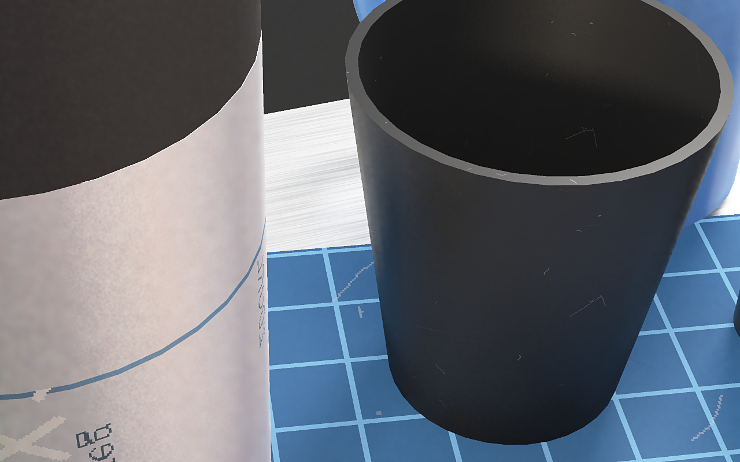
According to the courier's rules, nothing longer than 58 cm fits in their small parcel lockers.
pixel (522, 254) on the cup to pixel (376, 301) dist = 10 cm
